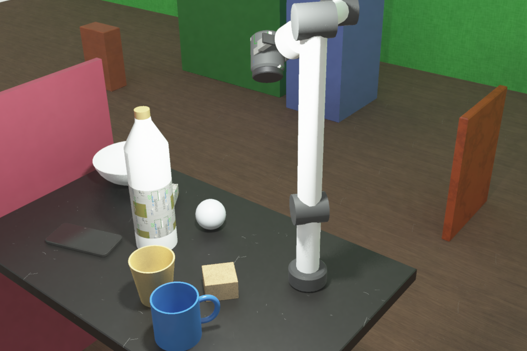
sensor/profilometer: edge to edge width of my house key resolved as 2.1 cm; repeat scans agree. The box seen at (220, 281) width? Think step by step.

Distance from the camera ≈ 120.2 cm
Endpoints: (203, 283), (237, 279)
Span in pixels = √((237 - 203)² + (283 - 279)²) = 34 px
Focal length ≈ 650 px
Physical span = distance from the camera · span in pixels / focal length = 120.2 · 34 / 650 = 6.3 cm
